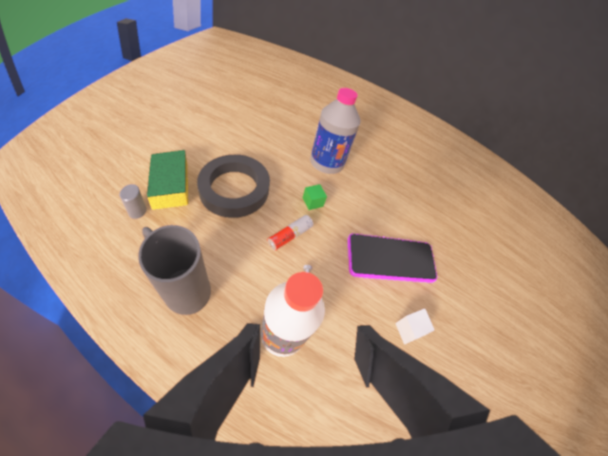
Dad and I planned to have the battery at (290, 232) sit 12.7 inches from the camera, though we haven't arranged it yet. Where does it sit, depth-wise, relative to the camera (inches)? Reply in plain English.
Close to 16.8 inches.
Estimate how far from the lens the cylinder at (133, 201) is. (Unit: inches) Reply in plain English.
It's about 15.2 inches away.
